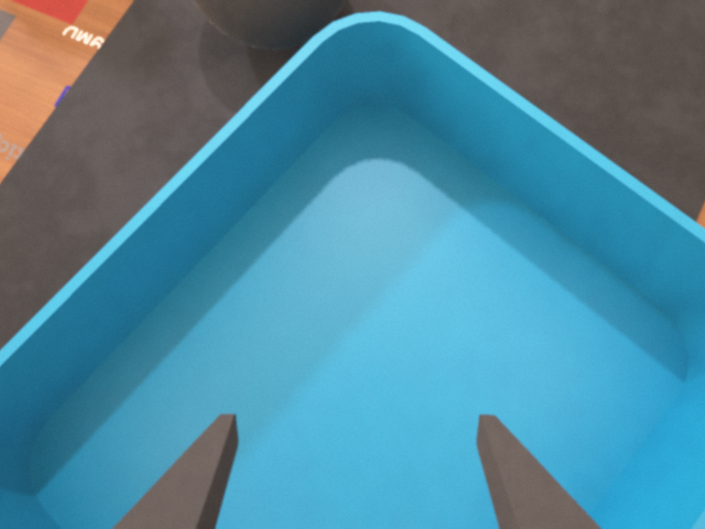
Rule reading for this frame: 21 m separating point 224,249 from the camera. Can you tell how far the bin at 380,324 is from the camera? The depth is 19.8 cm.
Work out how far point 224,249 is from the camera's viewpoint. Roughly 20.8 cm. The 21 m figure must have the wrong number or unit.
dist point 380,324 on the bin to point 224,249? Looks like 6.7 cm.
